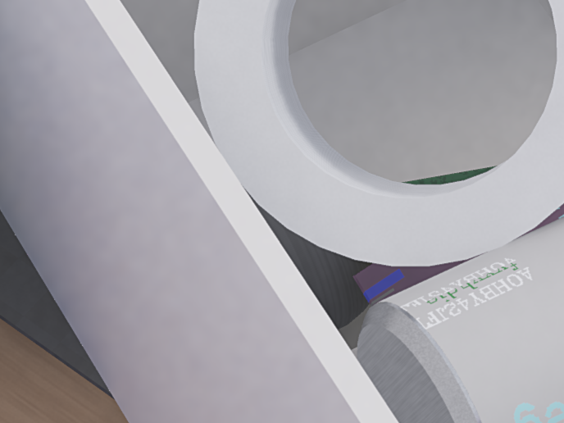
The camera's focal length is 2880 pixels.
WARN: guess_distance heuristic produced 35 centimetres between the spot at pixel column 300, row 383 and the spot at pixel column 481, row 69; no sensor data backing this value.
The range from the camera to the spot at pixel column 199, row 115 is 94 centimetres.
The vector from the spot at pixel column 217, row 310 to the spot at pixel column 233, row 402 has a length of 4 centimetres.
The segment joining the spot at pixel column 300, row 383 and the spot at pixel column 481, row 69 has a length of 30 centimetres.
